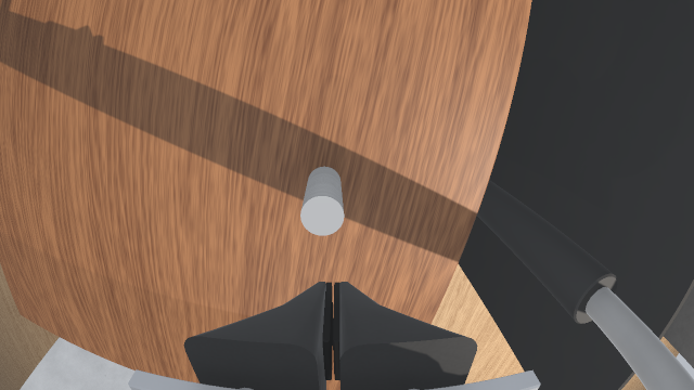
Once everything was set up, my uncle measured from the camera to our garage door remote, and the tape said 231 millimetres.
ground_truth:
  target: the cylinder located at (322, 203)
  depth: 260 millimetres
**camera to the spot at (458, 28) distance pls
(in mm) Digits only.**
298

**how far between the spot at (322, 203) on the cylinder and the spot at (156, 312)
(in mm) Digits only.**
366

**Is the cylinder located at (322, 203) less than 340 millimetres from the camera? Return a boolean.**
True

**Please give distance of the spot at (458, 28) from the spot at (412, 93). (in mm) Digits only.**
93

